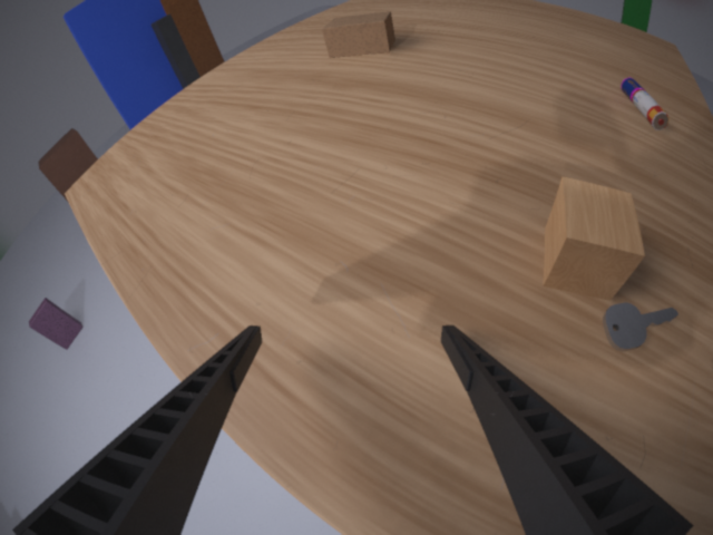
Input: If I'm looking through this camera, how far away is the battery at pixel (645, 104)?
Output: ~20.3 centimeters
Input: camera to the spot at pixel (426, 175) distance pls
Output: ~21.1 centimeters
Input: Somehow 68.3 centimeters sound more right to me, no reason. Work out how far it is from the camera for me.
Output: ~21.1 centimeters
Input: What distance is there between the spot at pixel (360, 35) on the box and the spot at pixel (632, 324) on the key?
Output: ~40.1 centimeters
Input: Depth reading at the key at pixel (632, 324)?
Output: ~12.4 centimeters
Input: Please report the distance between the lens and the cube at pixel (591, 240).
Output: ~11.6 centimeters
